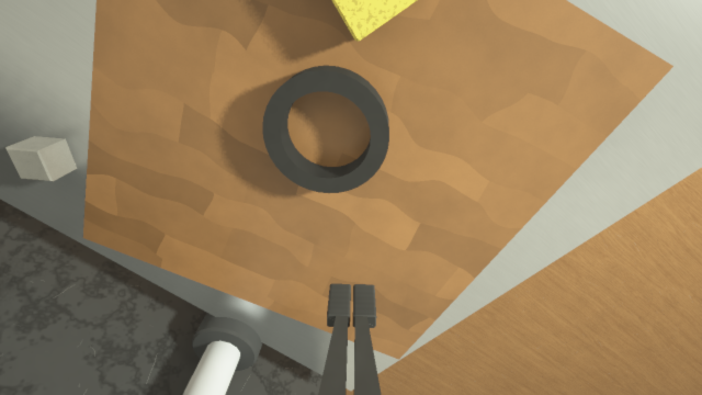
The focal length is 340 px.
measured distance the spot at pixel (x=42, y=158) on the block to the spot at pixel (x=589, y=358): 189 centimeters
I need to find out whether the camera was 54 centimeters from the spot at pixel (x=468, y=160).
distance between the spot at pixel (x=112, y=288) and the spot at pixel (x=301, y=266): 30 centimeters
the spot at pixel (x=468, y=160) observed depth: 31 centimeters
